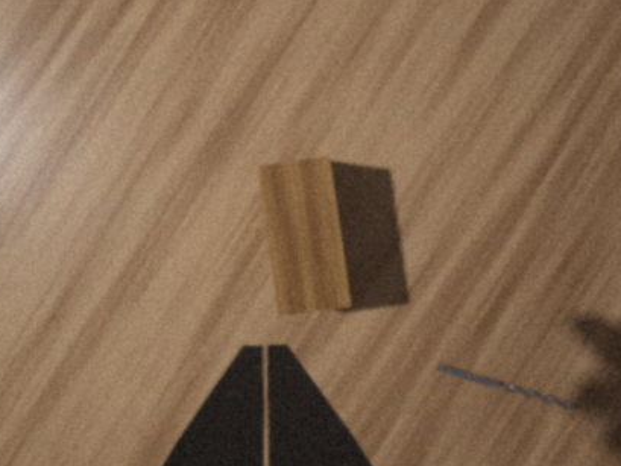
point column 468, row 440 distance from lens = 233 mm.
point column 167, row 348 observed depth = 223 mm.
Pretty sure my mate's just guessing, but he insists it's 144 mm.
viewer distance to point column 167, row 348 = 223 mm.
